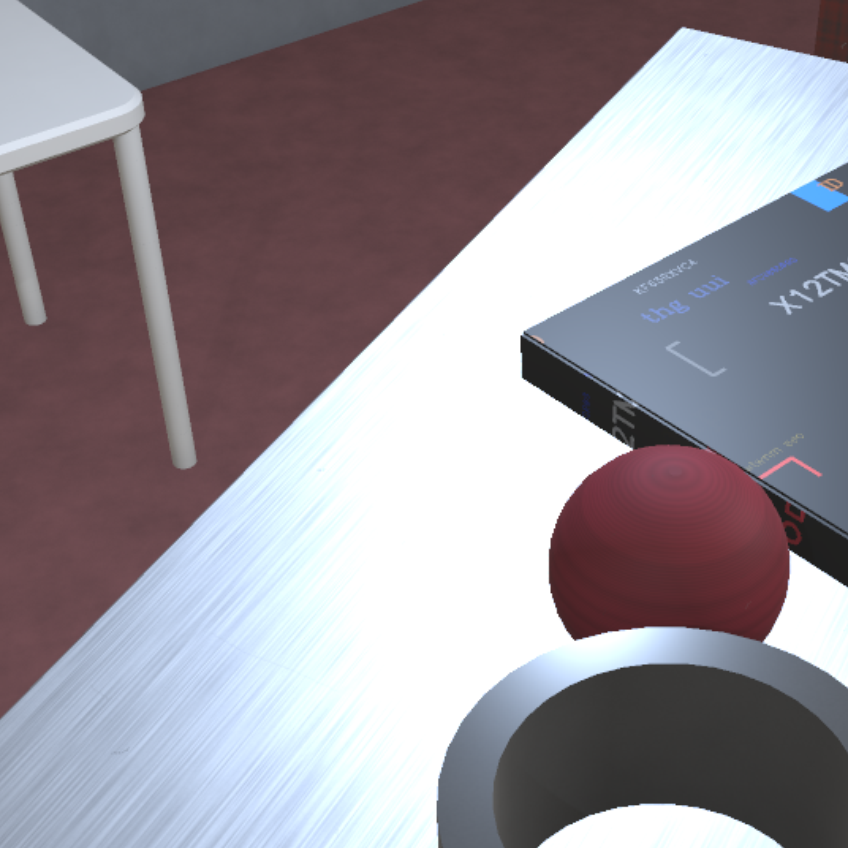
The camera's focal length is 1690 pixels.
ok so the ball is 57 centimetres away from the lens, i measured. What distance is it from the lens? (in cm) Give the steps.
Depth = 57.0 cm, as given
There's nothing to calculate: the depth is 57.0 cm.
